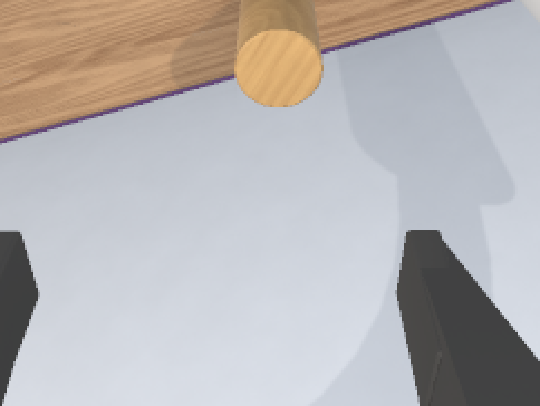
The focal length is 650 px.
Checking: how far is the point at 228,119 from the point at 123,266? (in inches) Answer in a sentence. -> It's about 11.9 inches.
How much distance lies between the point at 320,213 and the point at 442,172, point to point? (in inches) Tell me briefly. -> Just about 6 inches.
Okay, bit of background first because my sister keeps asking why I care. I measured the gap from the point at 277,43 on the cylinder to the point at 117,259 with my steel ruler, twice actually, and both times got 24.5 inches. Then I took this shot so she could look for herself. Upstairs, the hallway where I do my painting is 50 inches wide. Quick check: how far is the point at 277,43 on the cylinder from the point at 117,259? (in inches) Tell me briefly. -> Straight line: 24.5 inches.
